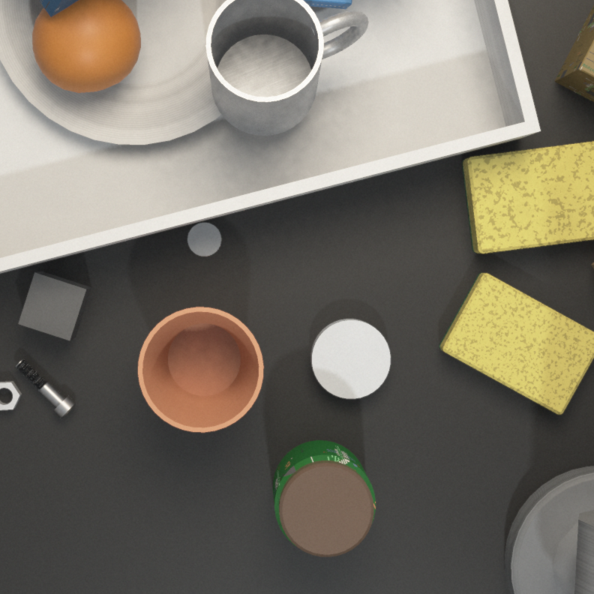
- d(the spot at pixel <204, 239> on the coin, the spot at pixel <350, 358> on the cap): 13.4cm
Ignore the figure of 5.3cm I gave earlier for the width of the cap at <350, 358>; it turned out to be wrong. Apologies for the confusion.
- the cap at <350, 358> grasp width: 5.5cm
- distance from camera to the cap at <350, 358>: 107.9cm
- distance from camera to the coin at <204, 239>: 109.3cm
